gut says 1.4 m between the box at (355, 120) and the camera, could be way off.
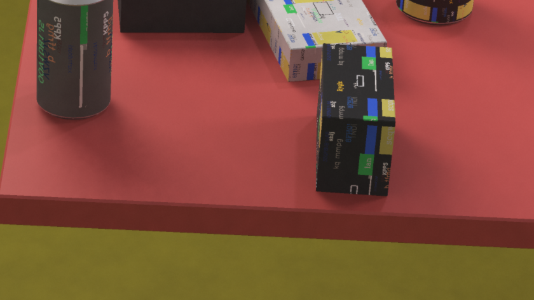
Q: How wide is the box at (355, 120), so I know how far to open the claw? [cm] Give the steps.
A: Distance from the camera: about 173.5 cm
Endpoints: (317, 117), (395, 122)
Size in pixels = sqrt((395 - 317)^2 + (122 - 117)^2) = 78 px
Focal length: about 2110 px
Actual size = distance from the camera * size in pixels / focal length = 173.5 * 78 / 2110 = 6.4 cm
